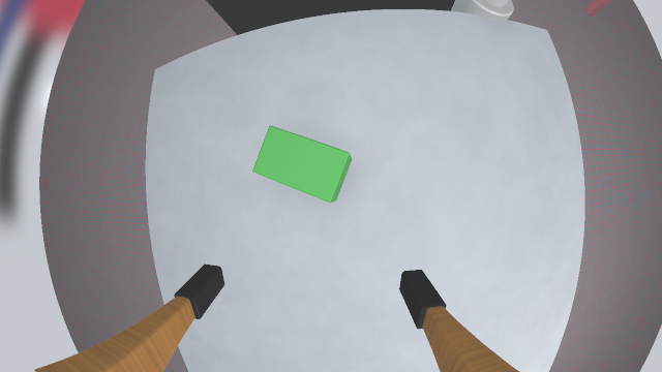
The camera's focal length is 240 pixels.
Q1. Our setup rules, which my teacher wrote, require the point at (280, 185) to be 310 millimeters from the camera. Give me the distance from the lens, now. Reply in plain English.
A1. That's 275 millimeters.

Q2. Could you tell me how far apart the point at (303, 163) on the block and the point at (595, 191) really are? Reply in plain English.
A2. About 1617 millimeters, straight-line.

